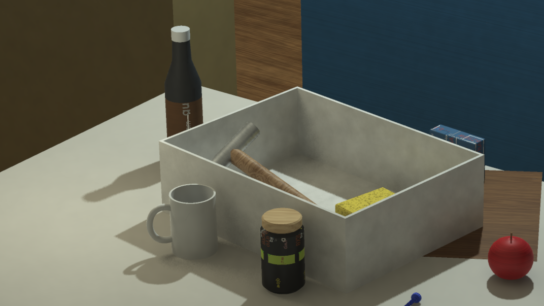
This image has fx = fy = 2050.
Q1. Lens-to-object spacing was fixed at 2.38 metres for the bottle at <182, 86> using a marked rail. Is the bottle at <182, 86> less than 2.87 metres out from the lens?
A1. yes

